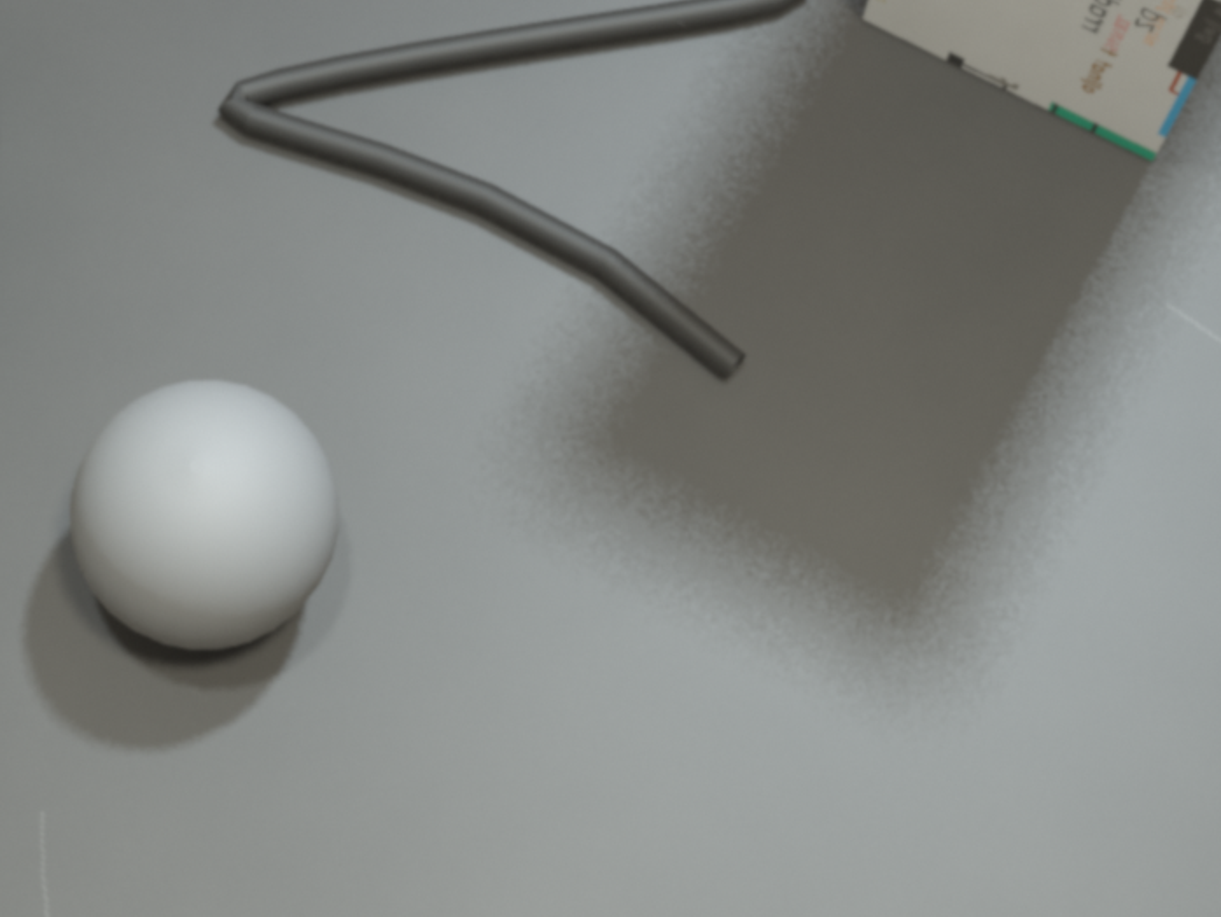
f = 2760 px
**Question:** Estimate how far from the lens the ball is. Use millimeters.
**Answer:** 420 millimetres

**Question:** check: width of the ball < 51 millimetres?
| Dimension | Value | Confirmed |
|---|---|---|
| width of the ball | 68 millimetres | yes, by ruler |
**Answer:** No

